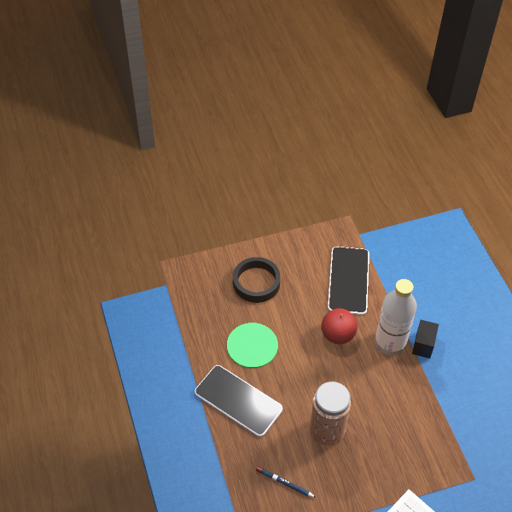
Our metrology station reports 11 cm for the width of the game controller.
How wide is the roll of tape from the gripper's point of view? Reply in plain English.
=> That'd be about 10 cm.
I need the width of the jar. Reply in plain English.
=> It's about 6 cm across.
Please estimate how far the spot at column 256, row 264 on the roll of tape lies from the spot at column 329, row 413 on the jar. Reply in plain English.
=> That's roughly 42 cm.
